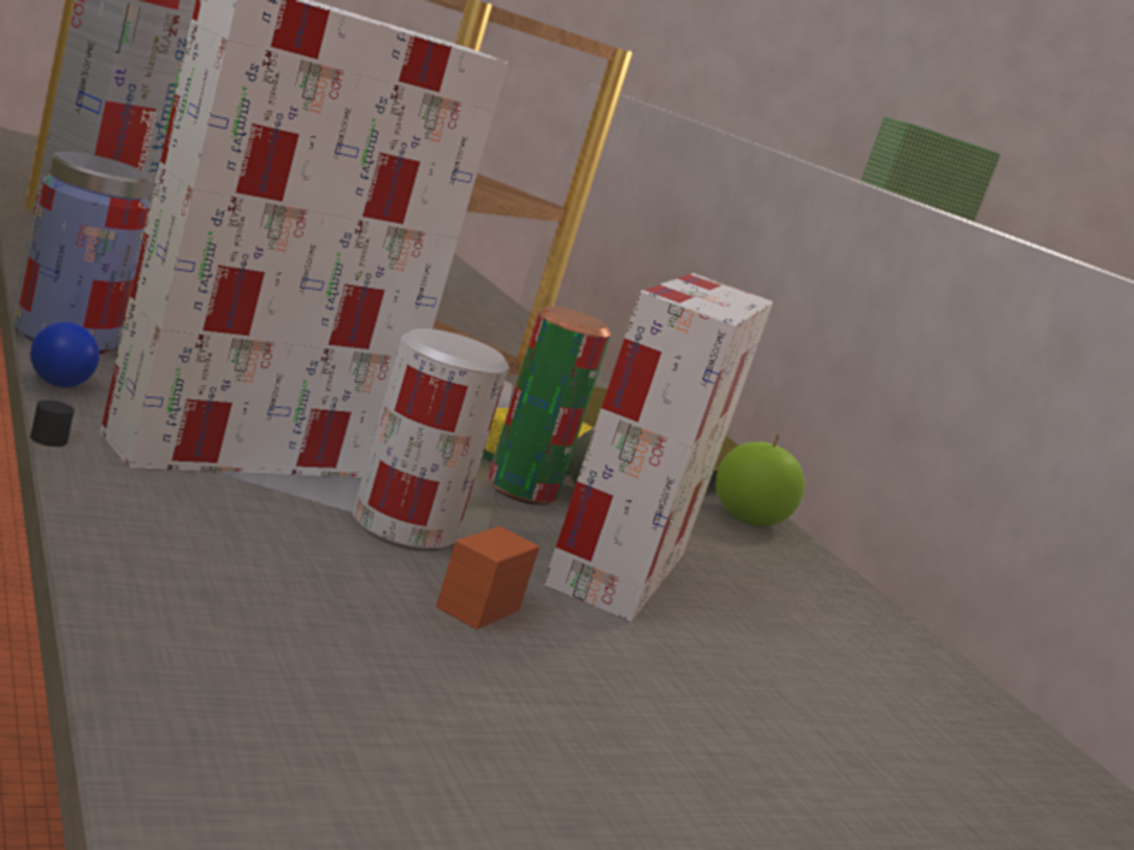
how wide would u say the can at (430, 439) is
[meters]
0.064

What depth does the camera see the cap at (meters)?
0.774

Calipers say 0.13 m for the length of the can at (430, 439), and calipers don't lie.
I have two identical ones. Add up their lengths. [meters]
0.26

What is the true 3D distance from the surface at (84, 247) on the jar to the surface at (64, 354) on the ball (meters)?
0.101

